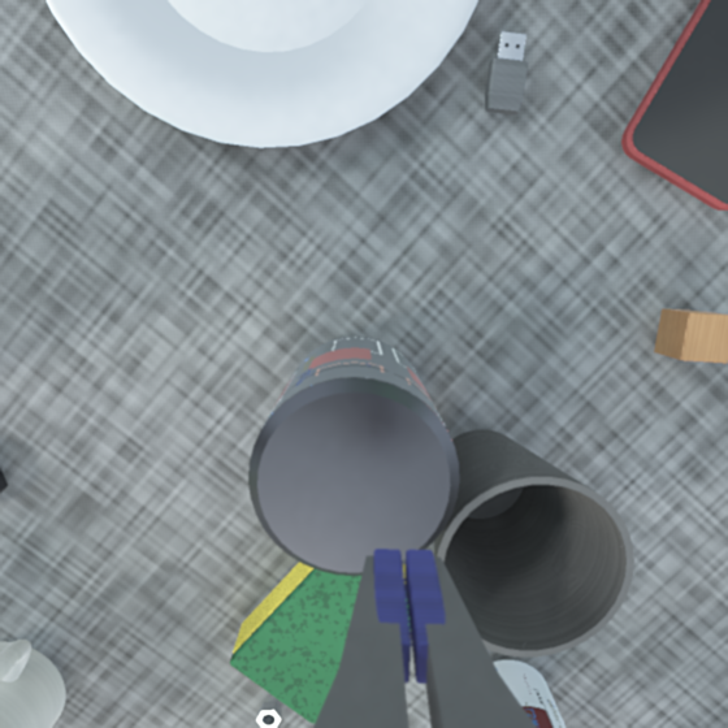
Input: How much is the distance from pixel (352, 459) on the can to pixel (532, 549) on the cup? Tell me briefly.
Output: 13.7 cm or so.
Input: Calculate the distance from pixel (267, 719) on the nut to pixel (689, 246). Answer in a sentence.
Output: I'd say 36.9 cm.
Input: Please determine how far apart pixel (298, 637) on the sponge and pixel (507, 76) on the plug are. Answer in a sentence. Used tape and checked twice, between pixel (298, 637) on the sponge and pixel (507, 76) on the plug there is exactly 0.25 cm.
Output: Roughly 30.5 cm. The 0.25 cm figure must have the wrong number or unit.
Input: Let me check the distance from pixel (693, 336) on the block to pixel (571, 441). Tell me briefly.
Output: Somewhere around 8.2 cm.
